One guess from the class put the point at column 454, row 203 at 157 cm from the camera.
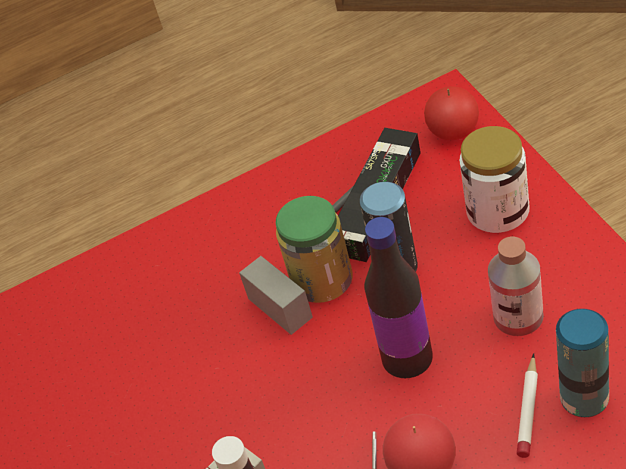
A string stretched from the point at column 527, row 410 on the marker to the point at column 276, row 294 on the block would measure 33 cm.
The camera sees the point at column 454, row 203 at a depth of 163 cm.
